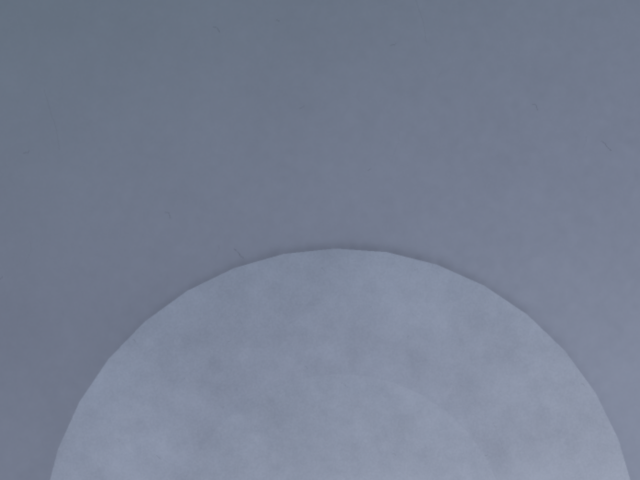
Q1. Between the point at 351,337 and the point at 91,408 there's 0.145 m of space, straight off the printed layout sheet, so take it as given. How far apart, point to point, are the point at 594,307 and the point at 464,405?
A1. approximately 0.091 m

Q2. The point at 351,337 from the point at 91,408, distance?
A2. 0.145 m

